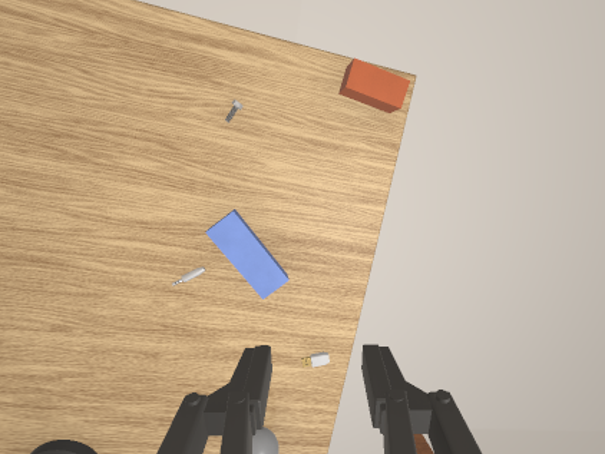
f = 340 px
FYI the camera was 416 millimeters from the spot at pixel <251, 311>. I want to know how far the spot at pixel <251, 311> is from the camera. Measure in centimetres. 41.6 cm
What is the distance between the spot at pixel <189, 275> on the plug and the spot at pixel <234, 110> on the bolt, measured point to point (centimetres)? 18.4 cm
